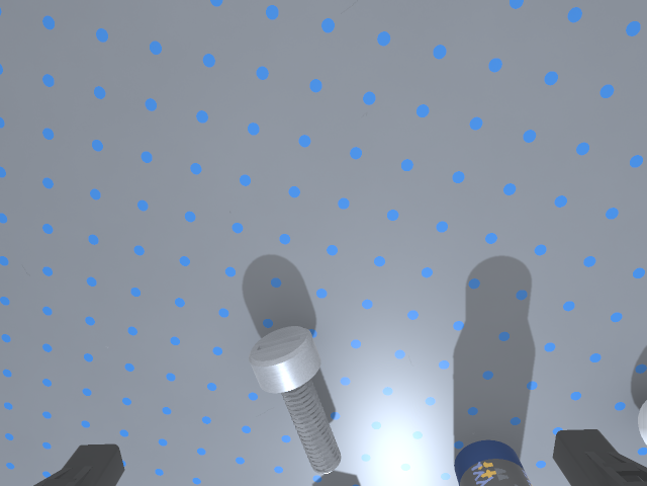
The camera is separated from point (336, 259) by 0.227 m.
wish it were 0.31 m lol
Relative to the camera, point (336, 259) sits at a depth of 0.227 m.
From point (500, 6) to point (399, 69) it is 0.053 m.
